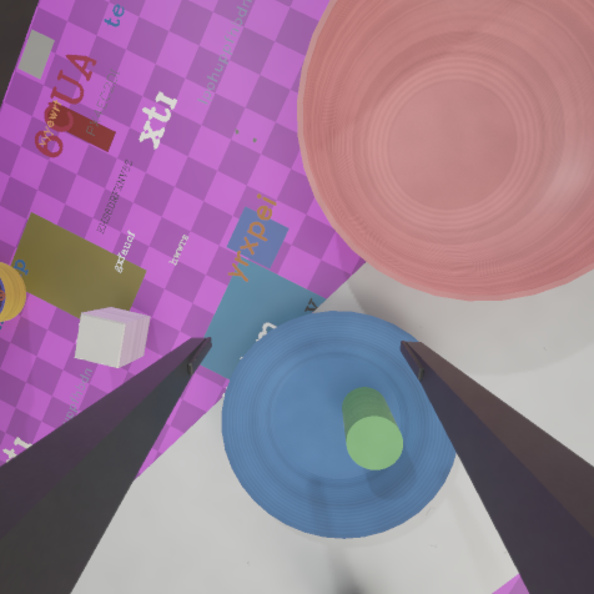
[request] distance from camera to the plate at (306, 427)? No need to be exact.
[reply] 22 centimetres.
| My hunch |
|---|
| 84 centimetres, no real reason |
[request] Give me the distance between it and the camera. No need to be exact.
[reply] 22 centimetres.
